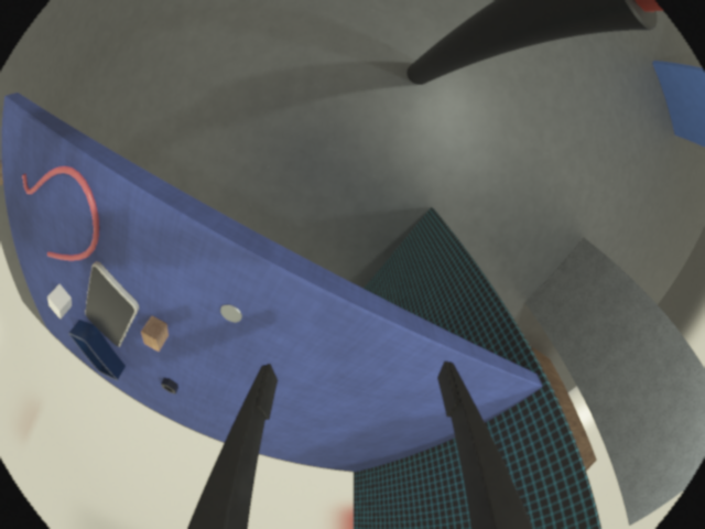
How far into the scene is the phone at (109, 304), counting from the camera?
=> around 191 mm
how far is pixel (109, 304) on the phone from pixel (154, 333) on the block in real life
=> around 85 mm
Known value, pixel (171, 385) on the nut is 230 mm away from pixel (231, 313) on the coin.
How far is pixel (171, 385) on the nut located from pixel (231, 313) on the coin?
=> 230 mm
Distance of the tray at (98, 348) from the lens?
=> around 223 mm
